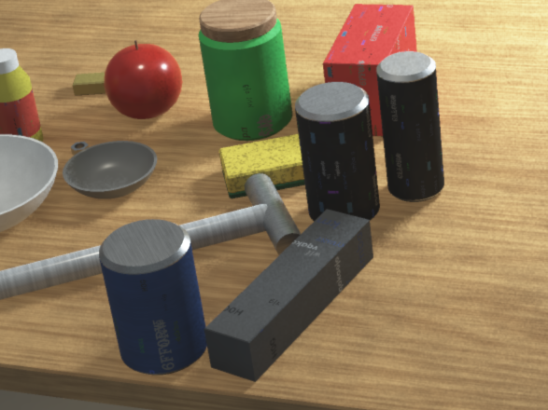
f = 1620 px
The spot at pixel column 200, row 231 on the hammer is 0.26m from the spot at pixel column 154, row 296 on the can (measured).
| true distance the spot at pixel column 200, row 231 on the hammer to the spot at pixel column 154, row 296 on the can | 0.26m. |
